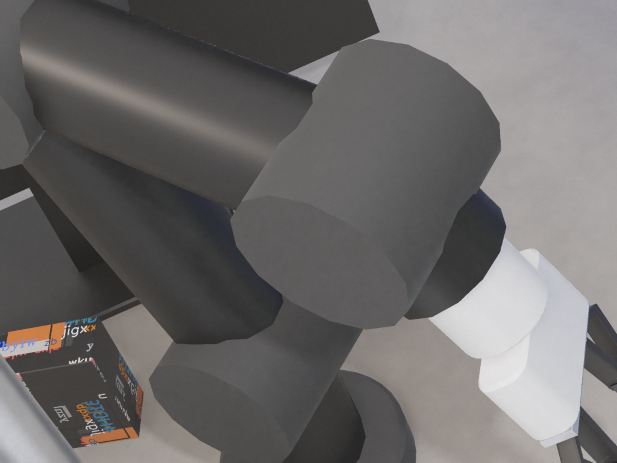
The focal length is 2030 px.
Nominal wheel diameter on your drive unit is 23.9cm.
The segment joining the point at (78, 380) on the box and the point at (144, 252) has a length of 26.2cm.
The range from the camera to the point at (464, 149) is 109.1cm.
